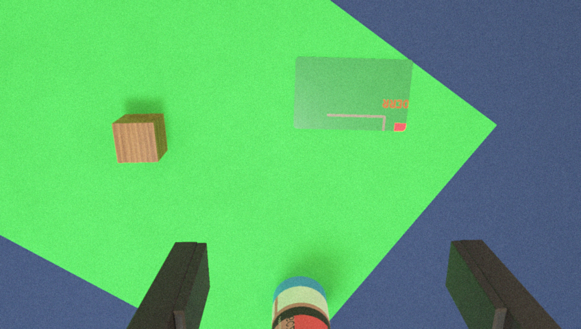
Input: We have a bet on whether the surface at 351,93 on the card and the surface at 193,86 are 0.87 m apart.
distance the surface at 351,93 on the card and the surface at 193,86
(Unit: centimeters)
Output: about 11.8 cm
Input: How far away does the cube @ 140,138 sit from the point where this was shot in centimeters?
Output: about 32.4 cm
